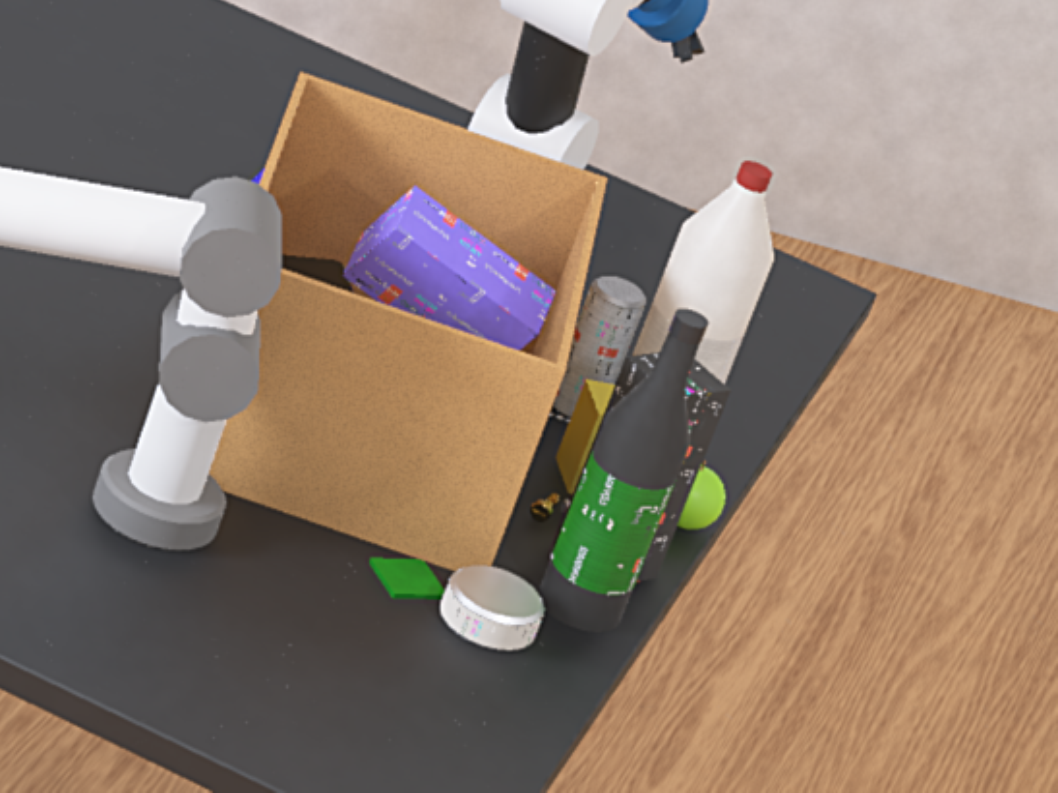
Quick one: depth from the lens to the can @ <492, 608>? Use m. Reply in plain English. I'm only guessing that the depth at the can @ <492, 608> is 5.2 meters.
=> It's roughly 4.23 meters from the lens.
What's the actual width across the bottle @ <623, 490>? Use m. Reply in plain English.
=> I'd put it at 0.07 meters.
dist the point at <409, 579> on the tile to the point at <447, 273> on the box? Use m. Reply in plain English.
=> approx 0.32 meters
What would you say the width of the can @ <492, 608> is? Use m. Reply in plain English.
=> Somewhere near 0.08 meters.
